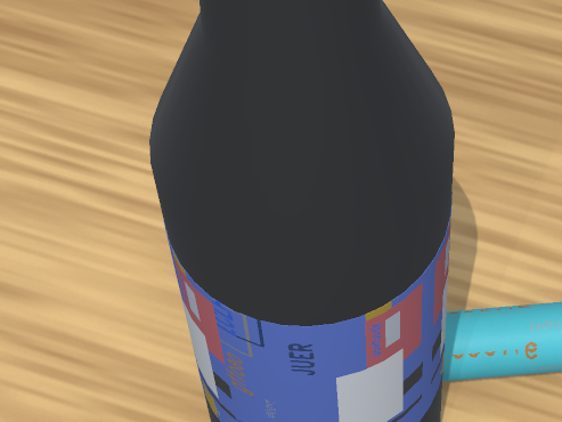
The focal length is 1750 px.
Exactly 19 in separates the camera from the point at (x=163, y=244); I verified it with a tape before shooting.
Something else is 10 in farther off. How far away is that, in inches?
29

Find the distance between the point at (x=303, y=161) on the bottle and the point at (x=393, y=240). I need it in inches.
1.1

